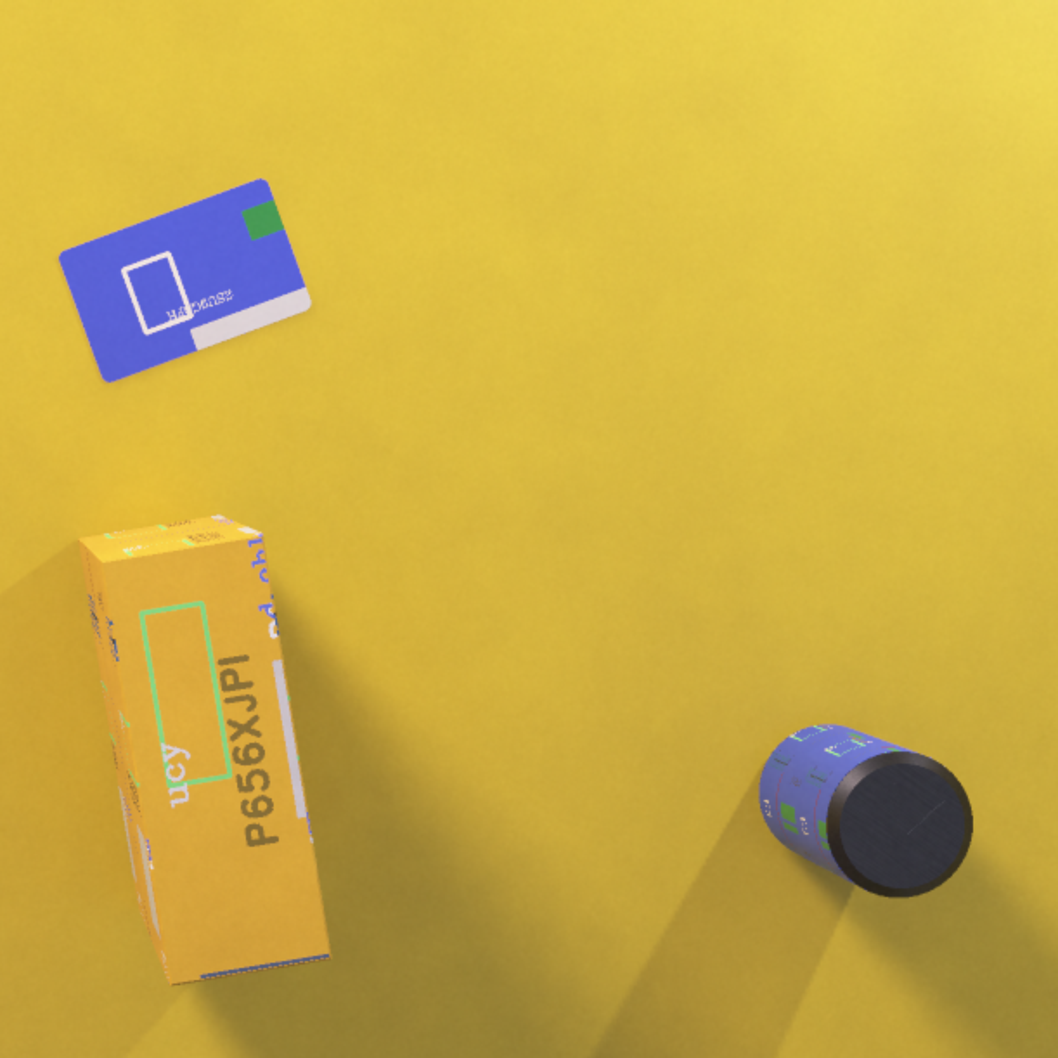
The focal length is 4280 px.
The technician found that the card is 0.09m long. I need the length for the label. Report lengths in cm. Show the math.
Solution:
Physical span ≈ 9.0 cm (given)
There's nothing to calculate: the length is 9.0 cm.
